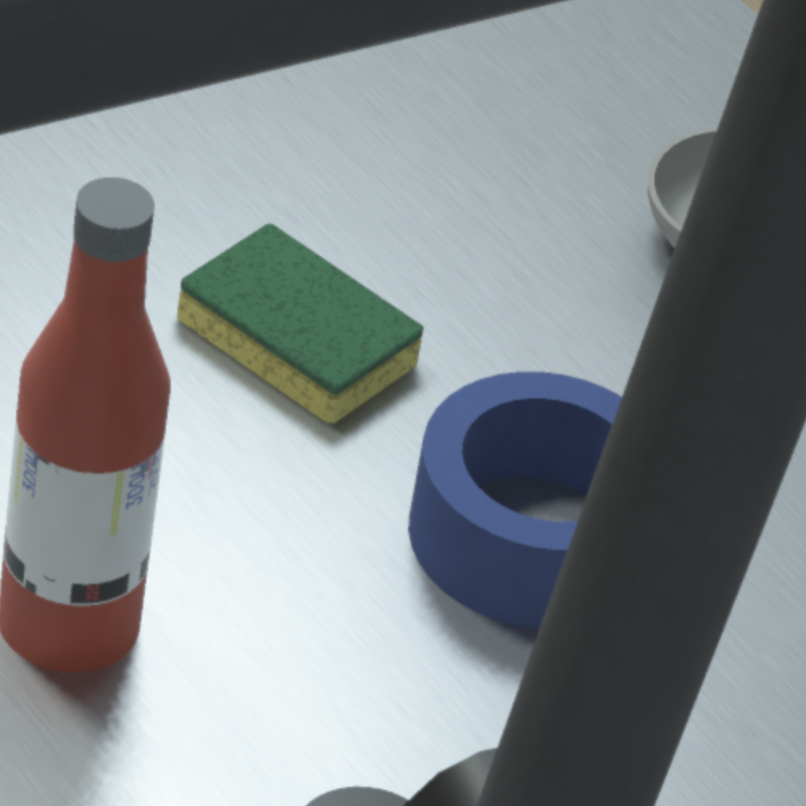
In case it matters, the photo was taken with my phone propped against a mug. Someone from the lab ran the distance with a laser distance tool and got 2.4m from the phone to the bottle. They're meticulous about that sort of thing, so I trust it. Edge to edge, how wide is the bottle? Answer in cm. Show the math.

Depth ≈ 240.0 cm (given)
Edge pixels: (17, 417), (164, 432)
Span in pixels = sqrt((164 - 17)^2 + (432 - 417)^2) = 148 px
Focal length ≈ 4610 px
True span = depth * span in pixels / focal length = 240.0 * 148 / 4610 = 7.7 cm
